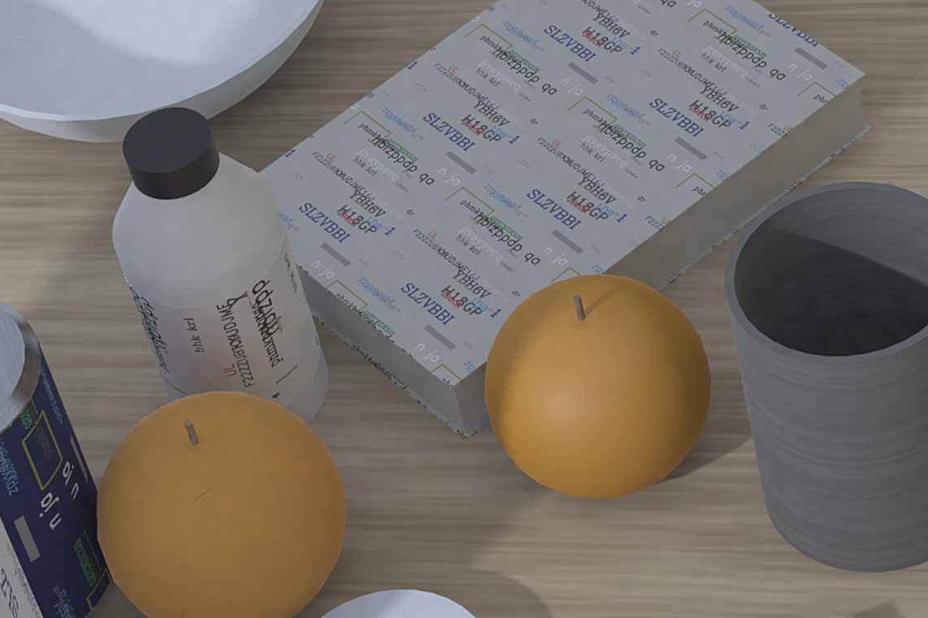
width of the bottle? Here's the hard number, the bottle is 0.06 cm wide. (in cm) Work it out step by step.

0.06 cm can't be right, so I'll go by the picture.
Depth ~ 126.3 cm
Edge pixels: (132, 299), (290, 248)
Size in the image = sqrt((290 - 132)**2 + (299 - 248)**2) = 166 px
Focal length ~ 3740 px
Real size = depth * size in the image / focal length = 126.3 * 166 / 3740 = 5.6 cm
